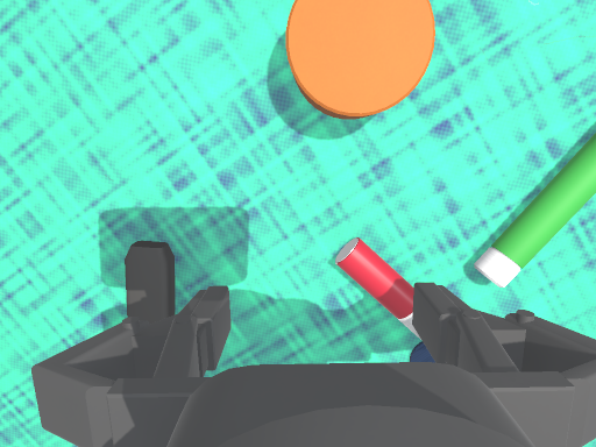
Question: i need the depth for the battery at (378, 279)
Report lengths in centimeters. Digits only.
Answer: 14.9

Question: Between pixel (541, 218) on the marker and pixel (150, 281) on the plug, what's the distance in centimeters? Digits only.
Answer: 15.5

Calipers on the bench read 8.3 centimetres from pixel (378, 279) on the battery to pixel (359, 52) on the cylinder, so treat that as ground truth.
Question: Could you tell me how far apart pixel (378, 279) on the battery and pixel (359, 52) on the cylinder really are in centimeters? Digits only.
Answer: 8.3

